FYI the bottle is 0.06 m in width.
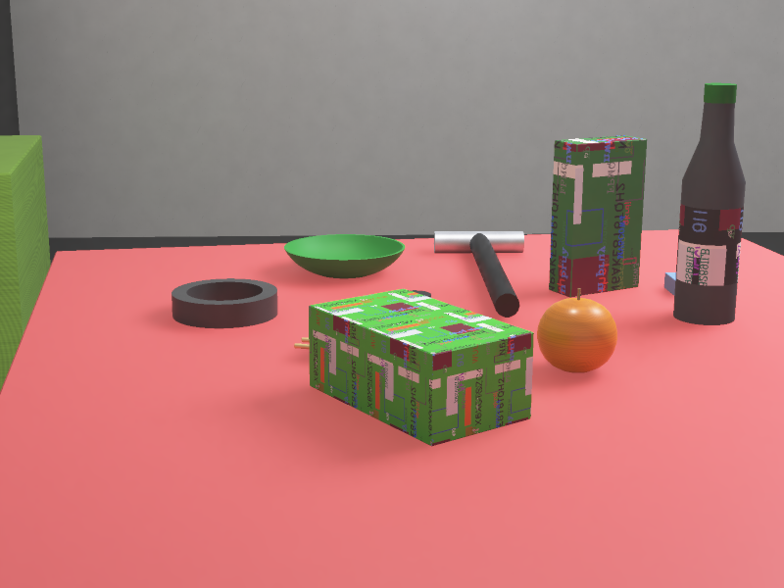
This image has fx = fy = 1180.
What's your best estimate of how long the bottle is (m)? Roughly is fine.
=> About 0.24 m.
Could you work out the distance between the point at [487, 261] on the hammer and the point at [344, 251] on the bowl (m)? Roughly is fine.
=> About 0.2 m.
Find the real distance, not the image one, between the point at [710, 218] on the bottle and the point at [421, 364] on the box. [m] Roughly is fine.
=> About 0.44 m.
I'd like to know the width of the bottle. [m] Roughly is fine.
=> 0.06 m.
